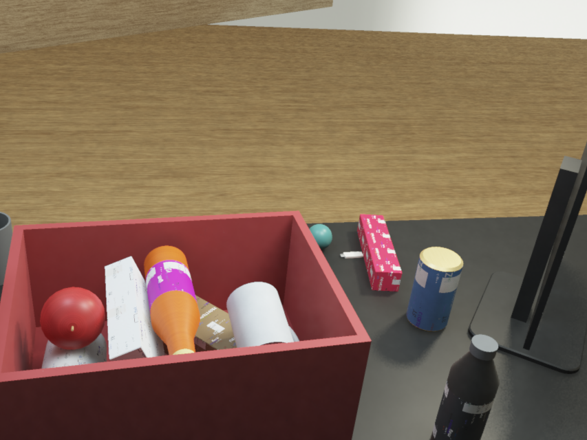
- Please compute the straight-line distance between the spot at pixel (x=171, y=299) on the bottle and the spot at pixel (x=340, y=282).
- about 0.404 m
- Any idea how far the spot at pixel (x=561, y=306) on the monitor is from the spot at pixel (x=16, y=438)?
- about 0.866 m
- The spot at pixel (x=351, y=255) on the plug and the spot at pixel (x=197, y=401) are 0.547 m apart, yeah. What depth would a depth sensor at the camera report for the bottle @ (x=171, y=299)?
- about 0.791 m
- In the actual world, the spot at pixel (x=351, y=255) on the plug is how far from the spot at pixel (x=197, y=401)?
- 0.547 m
